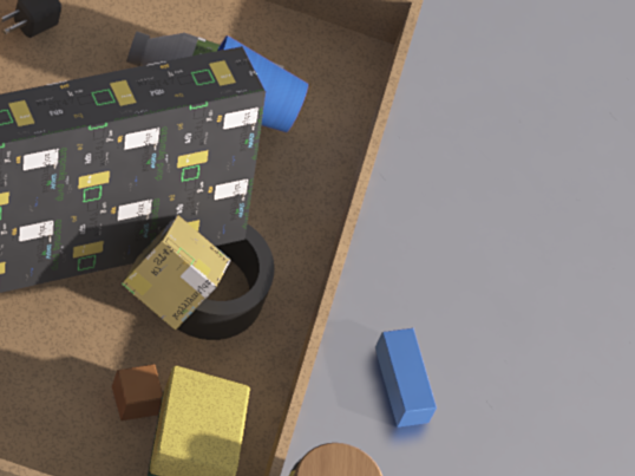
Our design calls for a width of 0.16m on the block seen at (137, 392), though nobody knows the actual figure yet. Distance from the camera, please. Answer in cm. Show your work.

True span ≈ 4.1 cm
Edge pixels: (114, 396), (161, 388)
Apparent span = √((161 - 114)² + (396 - 388)²) = 48 px
Focal length ≈ 2980 px
Distance = focal length × true span / apparent span = 2980 × 4.1 / 48 = 254.5 cm
